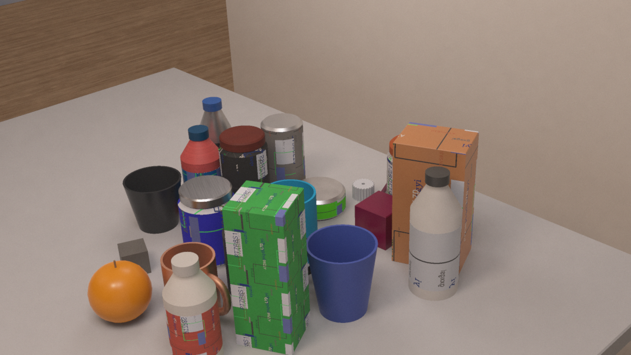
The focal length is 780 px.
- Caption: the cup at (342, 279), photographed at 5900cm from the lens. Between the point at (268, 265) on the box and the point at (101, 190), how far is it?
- My estimate is 53.1cm.
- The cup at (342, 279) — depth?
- It looks closer to 92.1cm, so I'd double-check that 5900cm.
